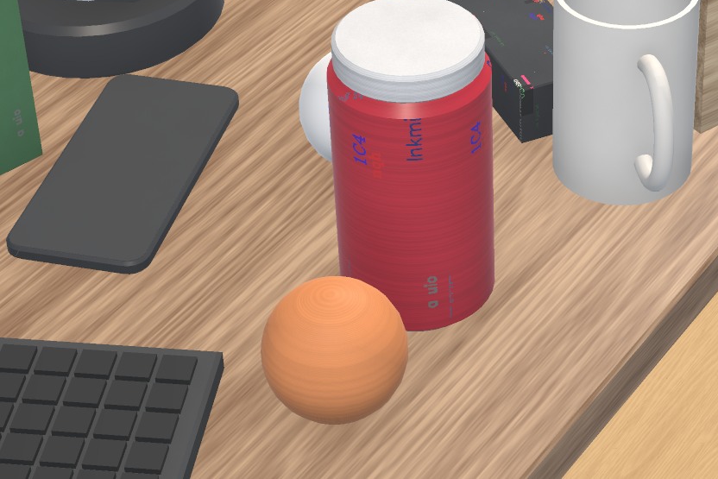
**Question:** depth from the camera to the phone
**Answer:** 113.4 cm

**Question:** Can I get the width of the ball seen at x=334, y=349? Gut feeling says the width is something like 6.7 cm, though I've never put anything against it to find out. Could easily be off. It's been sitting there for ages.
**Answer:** 6.5 cm

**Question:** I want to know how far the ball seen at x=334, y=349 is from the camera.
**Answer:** 95.3 cm

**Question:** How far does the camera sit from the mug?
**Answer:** 107.7 cm

